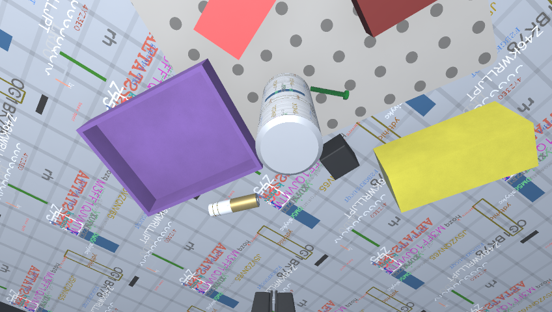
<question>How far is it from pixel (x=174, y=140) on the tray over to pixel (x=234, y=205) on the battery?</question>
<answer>Looks like 11 cm.</answer>
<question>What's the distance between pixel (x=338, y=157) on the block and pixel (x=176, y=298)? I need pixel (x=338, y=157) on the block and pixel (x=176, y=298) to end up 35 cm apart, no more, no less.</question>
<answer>It comes to 36.4 cm.</answer>
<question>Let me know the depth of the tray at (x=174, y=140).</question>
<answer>Close to 40.1 cm.</answer>
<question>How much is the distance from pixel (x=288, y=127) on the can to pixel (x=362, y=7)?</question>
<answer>~14.4 cm</answer>
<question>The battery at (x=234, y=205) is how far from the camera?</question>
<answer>Around 42.9 cm.</answer>
